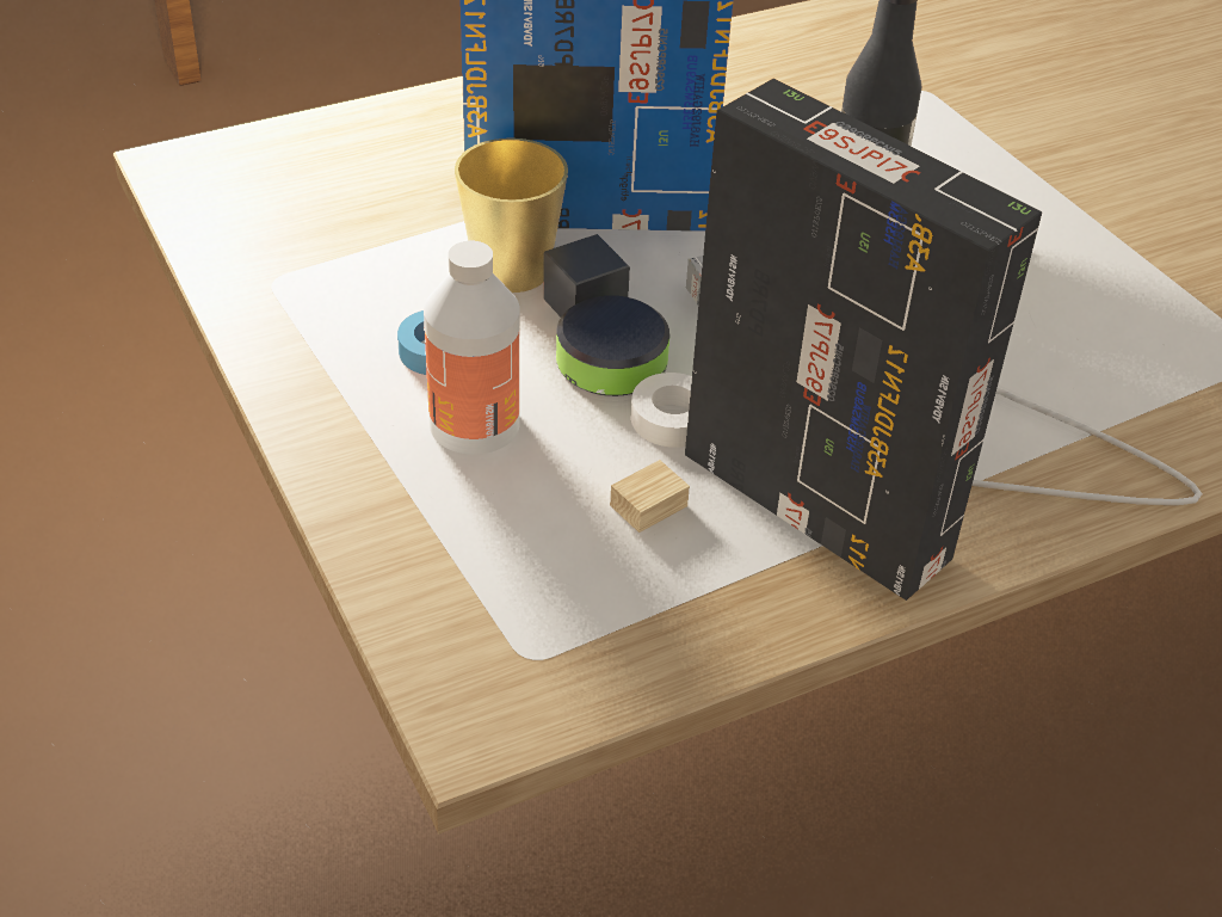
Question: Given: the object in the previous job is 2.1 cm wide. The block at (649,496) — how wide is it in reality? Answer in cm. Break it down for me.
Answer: Distance: about 116.1 cm
Edges: (618, 512), (681, 478)
Span in pixels = sqrt((681 - 618)^2 + (512 - 478)^2) = 72 px
Focal length: about 1680 px
True span = distance * span in pixels / focal length = 116.1 * 72 / 1680 = 5.0 cm
